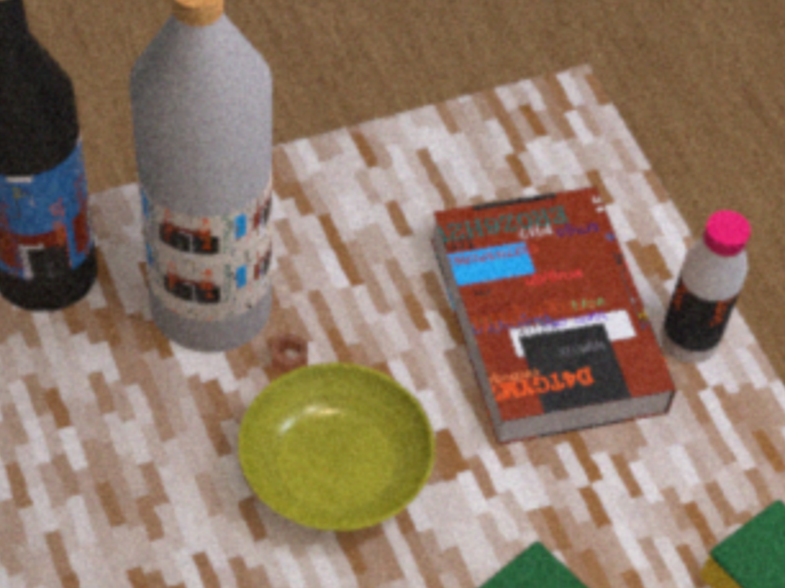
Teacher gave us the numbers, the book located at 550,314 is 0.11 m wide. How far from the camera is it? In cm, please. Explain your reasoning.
Physical span ≈ 11.0 cm (as stated)
Edge pixels: (465, 340), (634, 285)
Span in the image = sqrt((634 - 465)^2 + (340 - 285)^2) = 178 px
Focal length ≈ 1770 px
Distance = focal length * physical span / span in the image = 1770 * 11.0 / 178 = 109.4 cm
